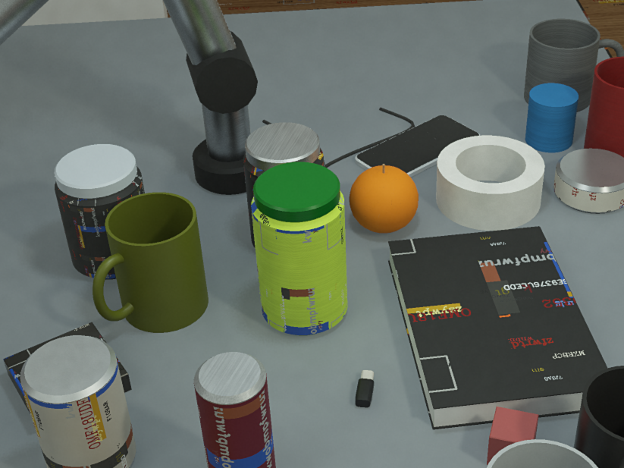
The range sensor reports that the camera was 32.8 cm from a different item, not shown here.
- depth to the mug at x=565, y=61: 121.6 cm
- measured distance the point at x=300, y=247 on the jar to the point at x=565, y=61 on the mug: 50.7 cm
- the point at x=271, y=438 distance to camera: 77.3 cm
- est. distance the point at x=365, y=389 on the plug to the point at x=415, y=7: 80.9 cm
